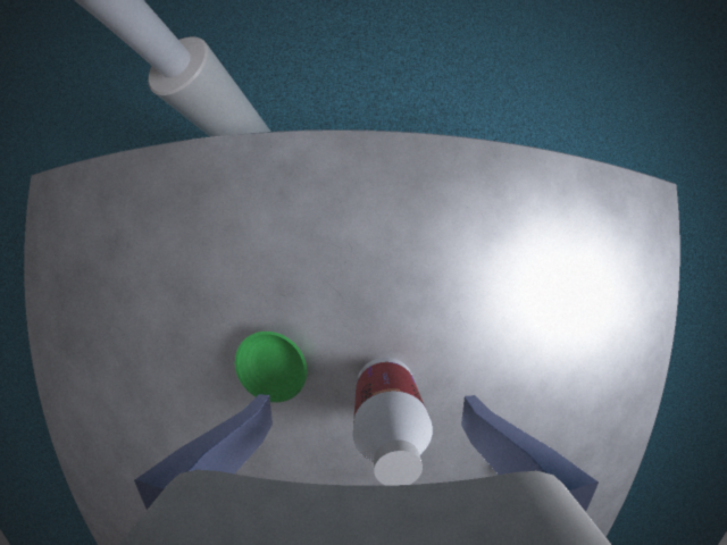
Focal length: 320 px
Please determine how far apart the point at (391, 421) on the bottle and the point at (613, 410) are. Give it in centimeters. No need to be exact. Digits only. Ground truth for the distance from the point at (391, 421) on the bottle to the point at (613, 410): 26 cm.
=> 26
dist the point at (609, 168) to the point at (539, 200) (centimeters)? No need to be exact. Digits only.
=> 9
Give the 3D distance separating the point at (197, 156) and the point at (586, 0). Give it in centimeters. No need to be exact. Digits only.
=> 131
